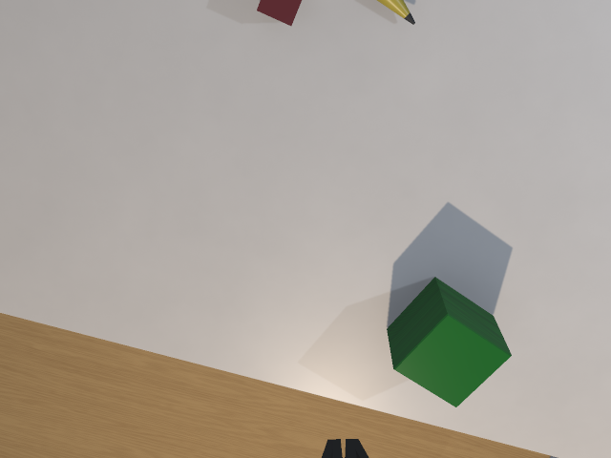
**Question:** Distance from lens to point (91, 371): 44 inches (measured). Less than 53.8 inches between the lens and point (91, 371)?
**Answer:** Yes.

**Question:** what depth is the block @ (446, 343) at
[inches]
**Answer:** Approx. 12.5 inches.

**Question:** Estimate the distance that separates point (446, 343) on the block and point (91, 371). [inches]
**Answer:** Approx. 37.4 inches.

